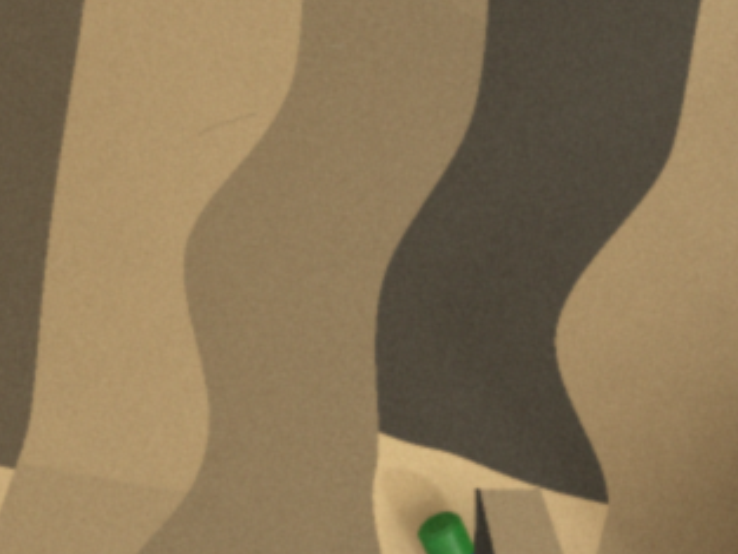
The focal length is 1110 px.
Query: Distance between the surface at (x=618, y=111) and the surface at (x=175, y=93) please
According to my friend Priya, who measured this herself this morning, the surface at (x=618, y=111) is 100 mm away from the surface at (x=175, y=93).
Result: 100 mm.
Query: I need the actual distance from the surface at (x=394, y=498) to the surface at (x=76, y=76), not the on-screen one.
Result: 126 mm.
